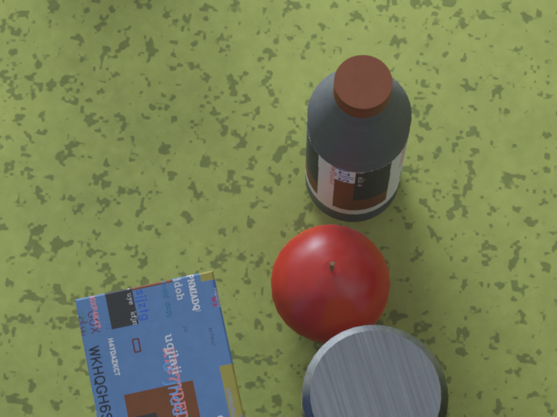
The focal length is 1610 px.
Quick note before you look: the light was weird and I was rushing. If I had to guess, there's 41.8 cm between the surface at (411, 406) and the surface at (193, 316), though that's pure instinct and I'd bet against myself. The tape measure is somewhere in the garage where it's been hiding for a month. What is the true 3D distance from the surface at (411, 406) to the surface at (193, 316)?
They're about 20.7 cm apart.
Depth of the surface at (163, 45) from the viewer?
Depth: 99.1 cm.
